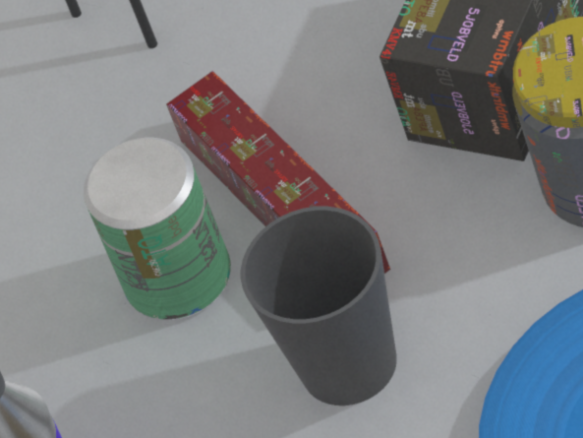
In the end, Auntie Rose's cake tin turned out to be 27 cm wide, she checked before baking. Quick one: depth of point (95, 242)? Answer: 322 cm
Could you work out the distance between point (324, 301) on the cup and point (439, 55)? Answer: 18 cm
